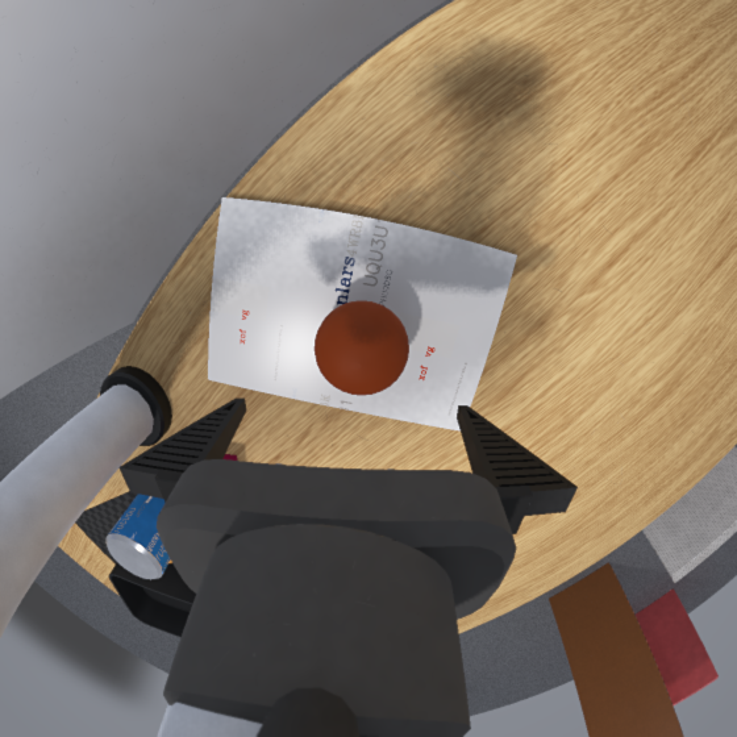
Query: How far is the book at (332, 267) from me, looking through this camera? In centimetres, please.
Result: Approx. 26.7 centimeters.
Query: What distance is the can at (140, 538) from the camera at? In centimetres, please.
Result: Approx. 29.3 centimeters.
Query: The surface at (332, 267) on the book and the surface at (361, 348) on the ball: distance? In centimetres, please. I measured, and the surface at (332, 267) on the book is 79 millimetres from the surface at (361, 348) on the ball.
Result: 7.9 centimeters.
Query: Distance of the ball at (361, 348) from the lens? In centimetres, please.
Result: Approx. 21.6 centimeters.
